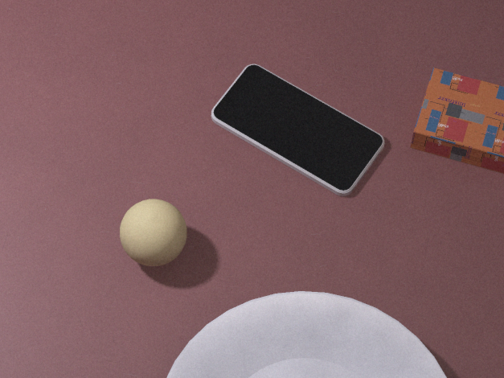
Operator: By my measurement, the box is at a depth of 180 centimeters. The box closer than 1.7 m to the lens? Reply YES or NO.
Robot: NO.
